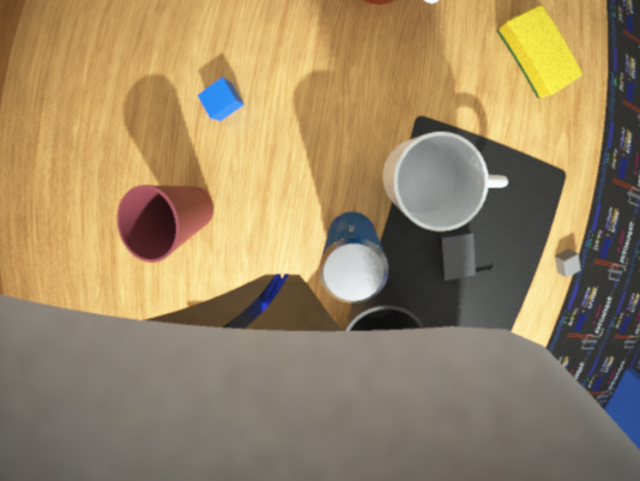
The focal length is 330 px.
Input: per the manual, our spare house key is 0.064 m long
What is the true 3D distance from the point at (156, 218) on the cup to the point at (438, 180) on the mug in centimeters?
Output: Approximately 31.7 centimeters
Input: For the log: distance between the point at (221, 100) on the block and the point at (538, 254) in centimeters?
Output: Approximately 42.3 centimeters
